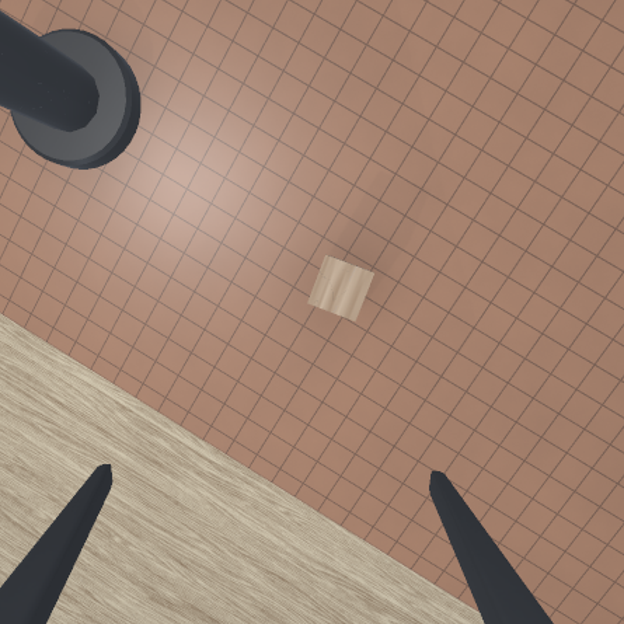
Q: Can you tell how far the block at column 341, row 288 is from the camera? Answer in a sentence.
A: It's roughly 377 mm from the lens.
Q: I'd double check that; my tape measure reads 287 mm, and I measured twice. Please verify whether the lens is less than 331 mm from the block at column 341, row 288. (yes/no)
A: Yes
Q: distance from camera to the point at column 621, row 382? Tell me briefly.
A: 306 mm from the camera.
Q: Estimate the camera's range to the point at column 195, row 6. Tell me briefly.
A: Depth: 306 mm.
